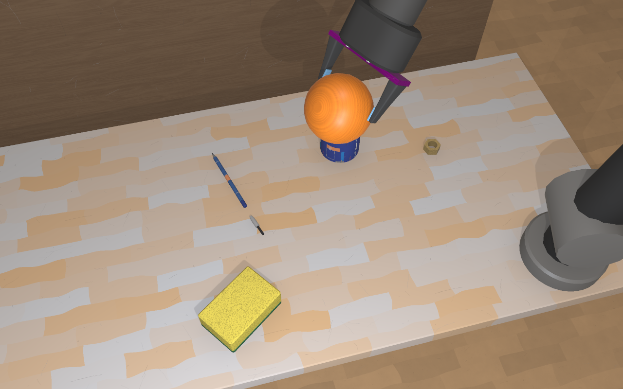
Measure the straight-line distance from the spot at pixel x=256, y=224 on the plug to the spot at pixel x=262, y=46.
0.434 m
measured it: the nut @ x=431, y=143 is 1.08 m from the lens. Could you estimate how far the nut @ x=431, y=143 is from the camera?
1.08 m
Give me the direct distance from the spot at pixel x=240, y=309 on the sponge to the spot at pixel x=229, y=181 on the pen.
0.25 m
